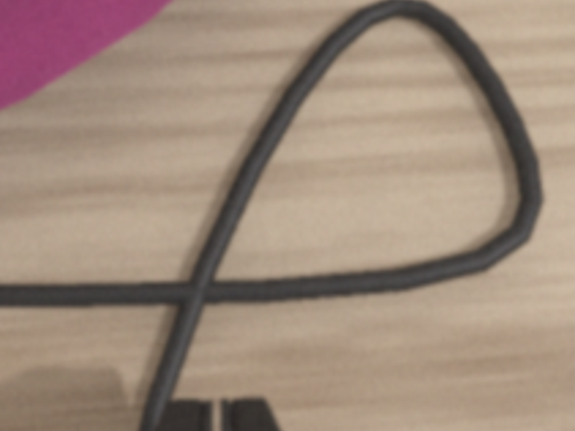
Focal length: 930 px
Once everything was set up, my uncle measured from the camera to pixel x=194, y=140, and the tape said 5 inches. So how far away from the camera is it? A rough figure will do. 5 inches
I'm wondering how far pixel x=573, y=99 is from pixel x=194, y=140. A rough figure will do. 2 inches
